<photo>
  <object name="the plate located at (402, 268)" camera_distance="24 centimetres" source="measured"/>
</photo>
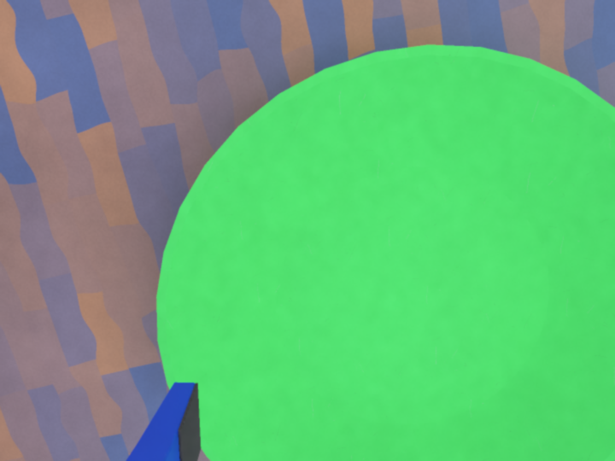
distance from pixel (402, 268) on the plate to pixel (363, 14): 10.7 centimetres.
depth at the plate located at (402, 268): 24 centimetres.
